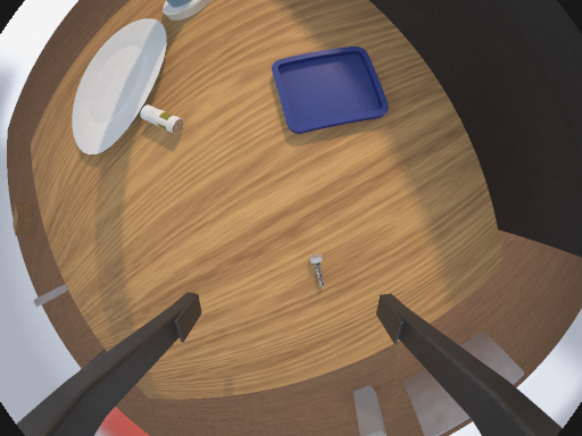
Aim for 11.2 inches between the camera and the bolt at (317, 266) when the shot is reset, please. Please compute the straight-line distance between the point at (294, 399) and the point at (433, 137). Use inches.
approx. 71.1 inches
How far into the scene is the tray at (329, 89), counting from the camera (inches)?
approx. 8.3 inches
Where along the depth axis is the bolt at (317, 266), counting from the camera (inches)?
approx. 9.2 inches
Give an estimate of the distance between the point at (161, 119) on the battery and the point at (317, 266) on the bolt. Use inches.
approx. 10.2 inches
